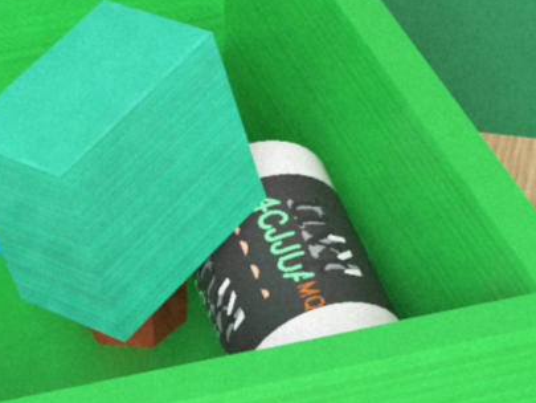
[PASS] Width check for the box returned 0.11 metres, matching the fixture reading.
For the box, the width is 0.11 metres.
